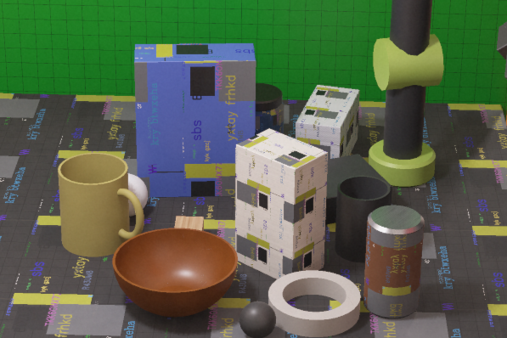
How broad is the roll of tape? 0.11 m
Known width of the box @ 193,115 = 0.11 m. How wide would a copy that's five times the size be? 0.55 m
